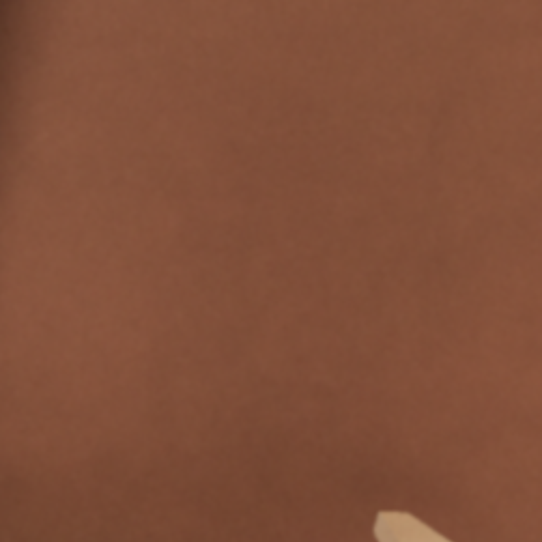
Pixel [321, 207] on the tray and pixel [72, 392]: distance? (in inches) 2.2
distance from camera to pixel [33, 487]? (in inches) 3.8
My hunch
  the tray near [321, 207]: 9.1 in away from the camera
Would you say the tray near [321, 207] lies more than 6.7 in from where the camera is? no
